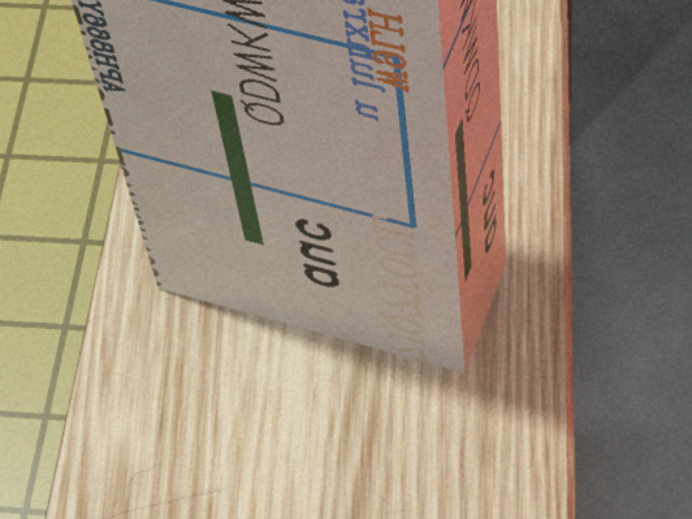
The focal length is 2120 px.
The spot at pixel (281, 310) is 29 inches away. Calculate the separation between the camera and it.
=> The spot at pixel (281, 310) has a depth from the camera of 29 inches.
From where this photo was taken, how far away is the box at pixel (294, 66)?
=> The box at pixel (294, 66) sits 23.9 inches from the camera.
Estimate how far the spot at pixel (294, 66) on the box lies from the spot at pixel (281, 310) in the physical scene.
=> As the crow flies, the spot at pixel (294, 66) on the box to the spot at pixel (281, 310) is 5.9 inches.
